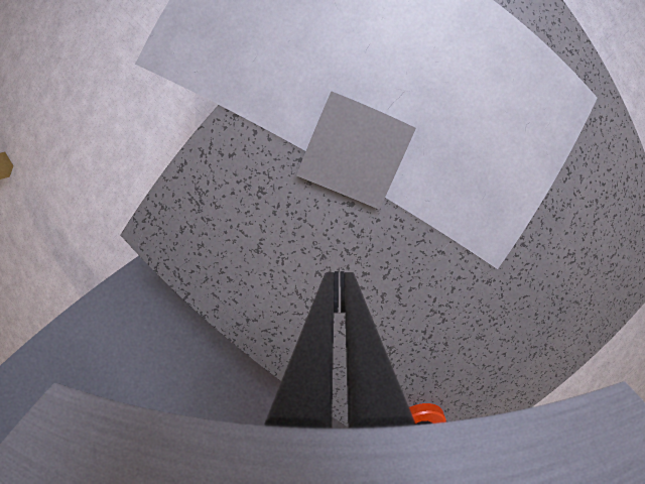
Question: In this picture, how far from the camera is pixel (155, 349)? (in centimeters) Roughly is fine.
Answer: 55

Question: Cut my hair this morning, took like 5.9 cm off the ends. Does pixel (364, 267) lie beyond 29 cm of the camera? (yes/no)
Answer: yes

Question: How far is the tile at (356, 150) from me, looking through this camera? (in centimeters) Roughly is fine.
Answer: 37

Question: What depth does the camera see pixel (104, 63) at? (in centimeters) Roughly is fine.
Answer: 92

